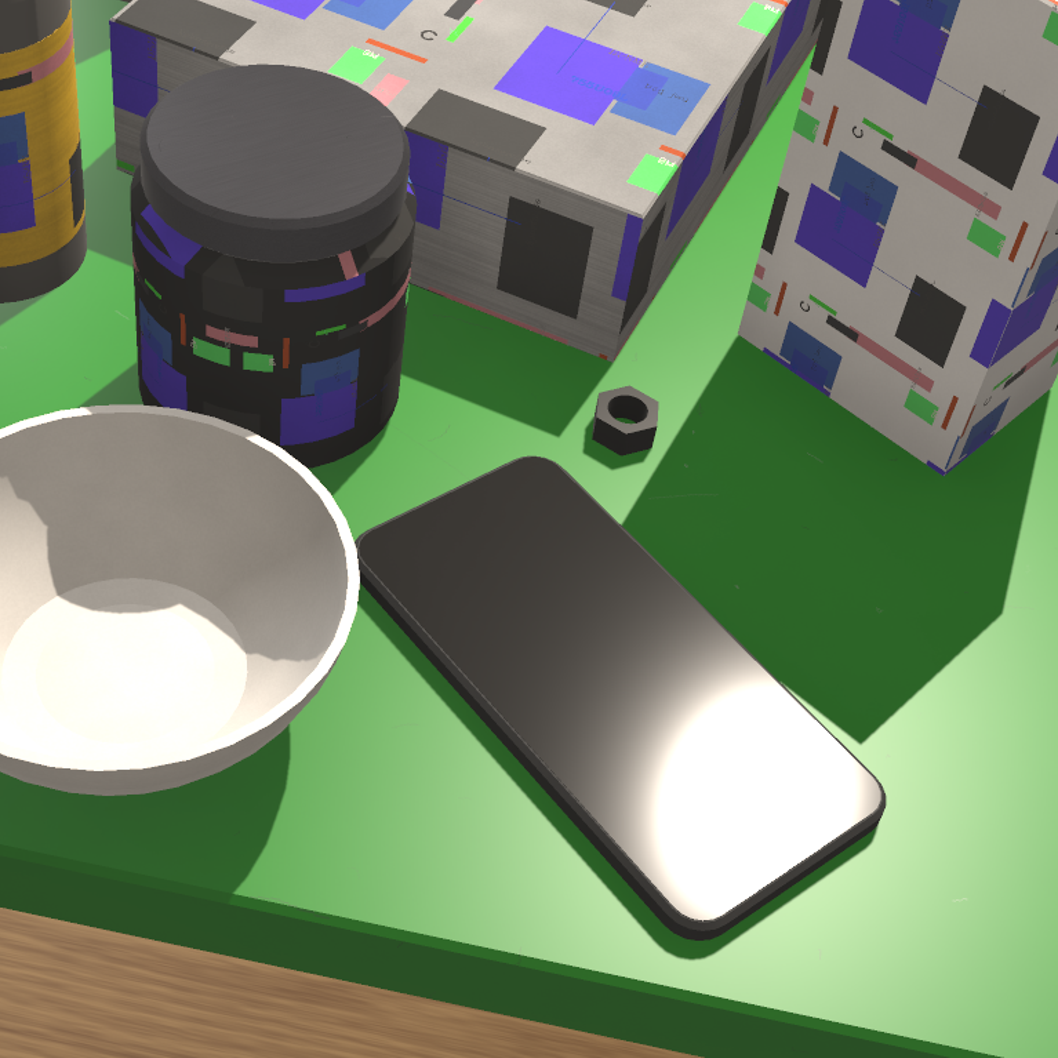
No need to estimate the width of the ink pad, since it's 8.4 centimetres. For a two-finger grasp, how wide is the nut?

approx. 1.9 centimetres

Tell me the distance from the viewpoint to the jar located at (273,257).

approx. 49.8 centimetres

